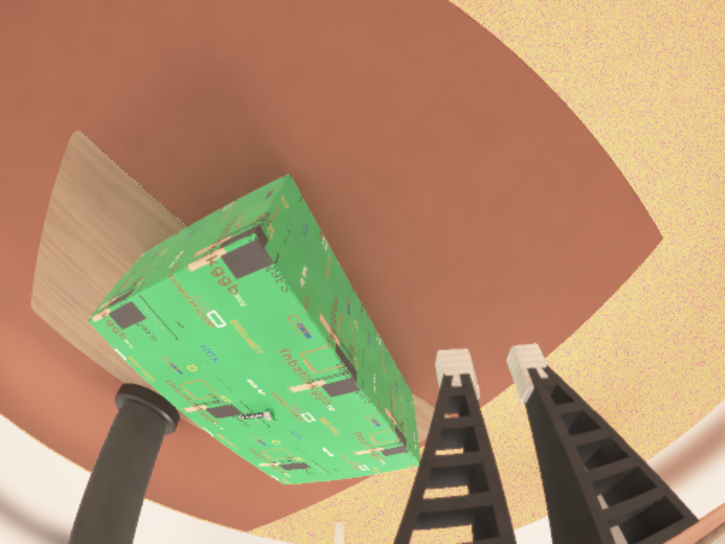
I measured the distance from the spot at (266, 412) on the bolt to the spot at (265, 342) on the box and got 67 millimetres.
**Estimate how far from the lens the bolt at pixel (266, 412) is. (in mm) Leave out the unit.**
211

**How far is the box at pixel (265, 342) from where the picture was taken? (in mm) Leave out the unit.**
178

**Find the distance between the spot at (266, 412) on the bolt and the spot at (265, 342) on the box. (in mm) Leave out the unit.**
67

